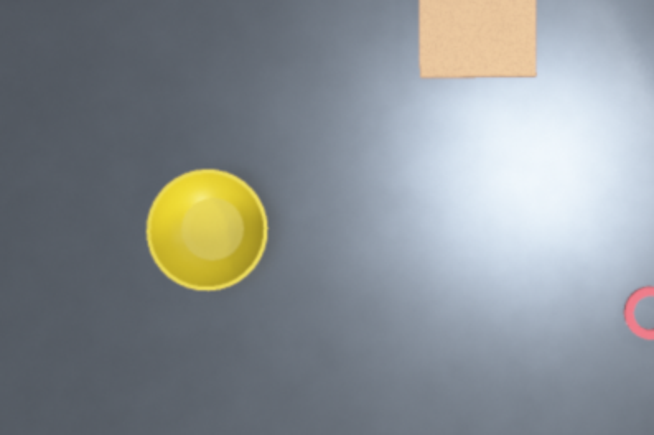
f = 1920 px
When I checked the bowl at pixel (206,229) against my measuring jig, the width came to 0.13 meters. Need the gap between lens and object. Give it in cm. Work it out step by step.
True span = 13.0 cm (from the question)
Opposite edges: (147, 229), (266, 229)
Span in pixels = 266 - 147 = 119 px
Distance from the camera = focal length * true span / span in pixels = 1920 * 13.0 / 119 = 209.7 cm
